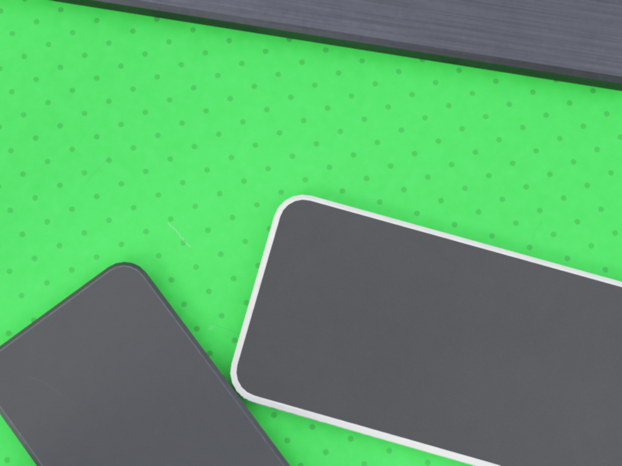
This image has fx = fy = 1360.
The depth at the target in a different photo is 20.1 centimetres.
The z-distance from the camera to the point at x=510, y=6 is 49.1 centimetres.
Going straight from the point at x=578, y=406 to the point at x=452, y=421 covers 4.4 centimetres.
